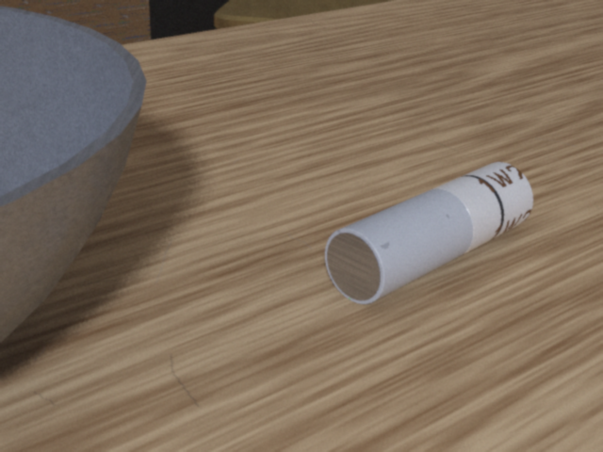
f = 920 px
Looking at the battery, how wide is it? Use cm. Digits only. 2
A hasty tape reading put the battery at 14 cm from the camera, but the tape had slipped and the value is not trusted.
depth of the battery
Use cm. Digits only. 24.4
